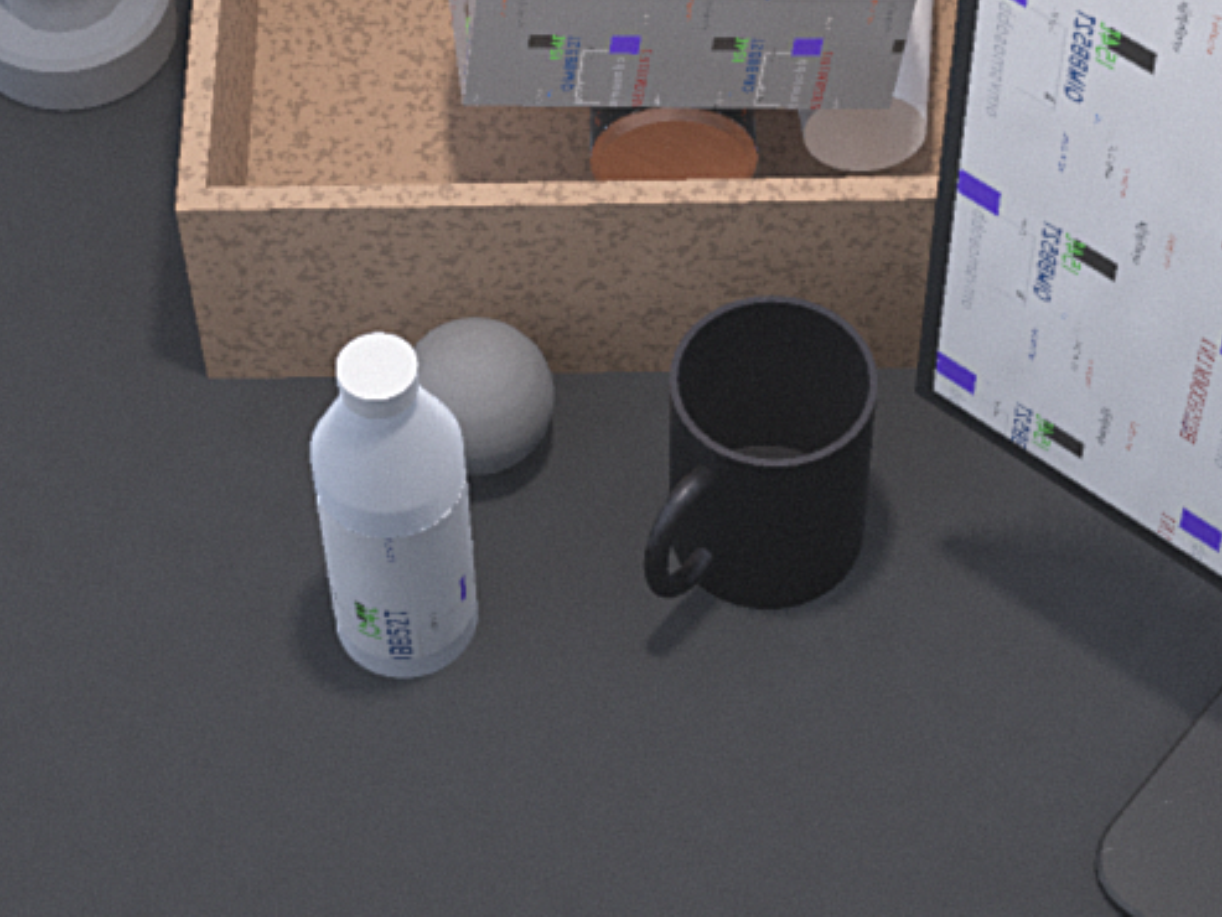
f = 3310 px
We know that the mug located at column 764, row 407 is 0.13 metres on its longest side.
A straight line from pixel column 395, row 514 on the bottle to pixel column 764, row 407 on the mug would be 0.2 metres long.
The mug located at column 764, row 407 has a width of 0.08 metres.
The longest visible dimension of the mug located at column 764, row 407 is 0.13 metres.
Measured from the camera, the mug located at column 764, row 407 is 1.38 metres away.
